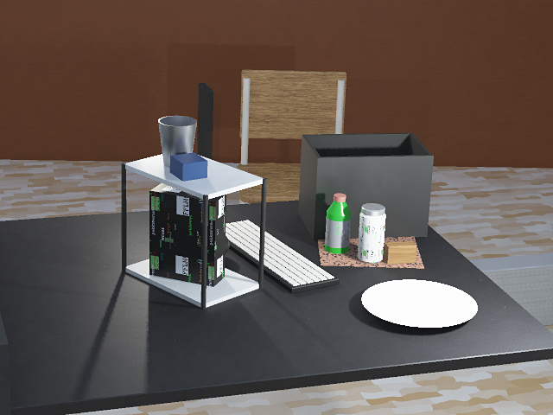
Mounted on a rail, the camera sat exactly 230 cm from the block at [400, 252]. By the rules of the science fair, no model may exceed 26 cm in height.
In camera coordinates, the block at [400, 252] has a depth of 230 cm.
